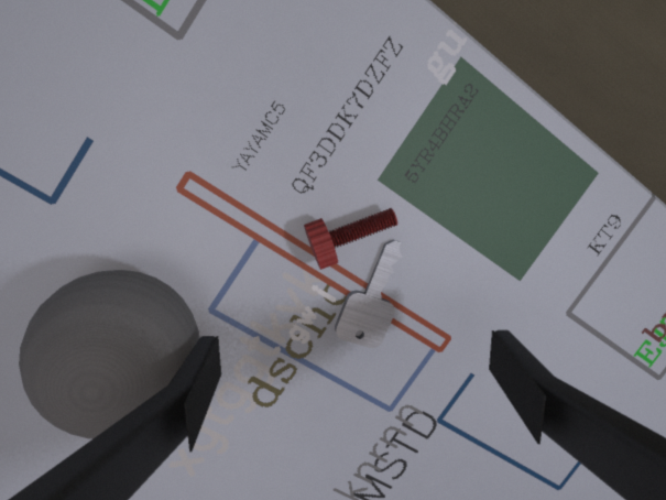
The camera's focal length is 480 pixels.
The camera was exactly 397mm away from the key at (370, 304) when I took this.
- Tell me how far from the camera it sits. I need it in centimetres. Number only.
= 39.7
